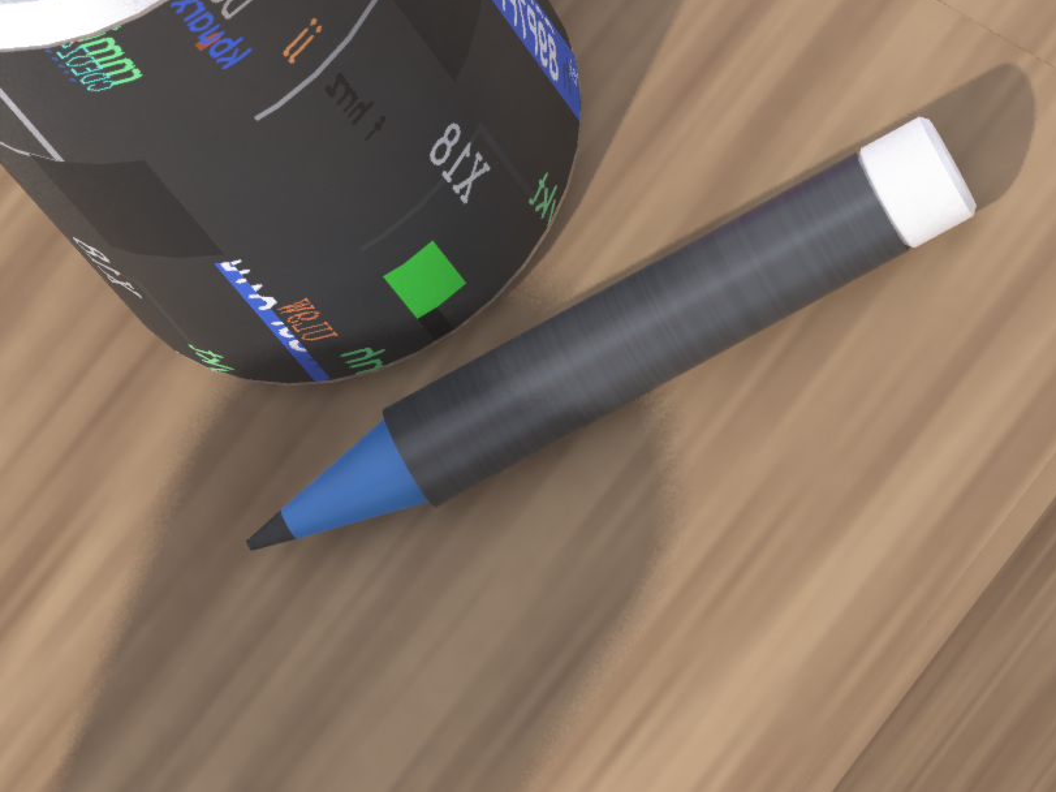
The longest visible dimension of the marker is 11.1 centimetres.
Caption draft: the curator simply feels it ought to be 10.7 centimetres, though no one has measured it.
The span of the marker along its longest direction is 11.1 centimetres.
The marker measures 1.5 centimetres across.
